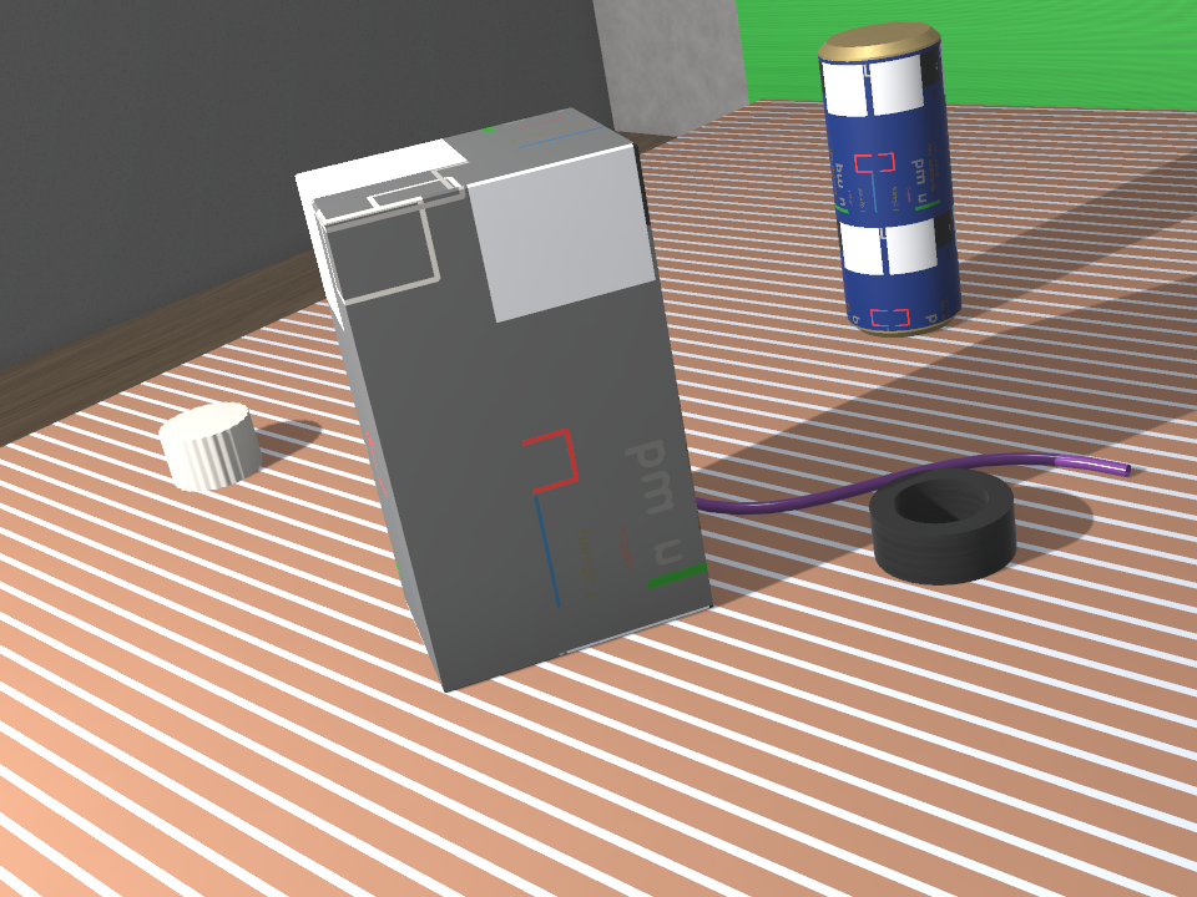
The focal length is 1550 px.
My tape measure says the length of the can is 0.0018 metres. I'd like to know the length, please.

I think there's been a mix-up: it looks like 0.138 metres, not 0.0018 metres.

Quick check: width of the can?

0.051 metres

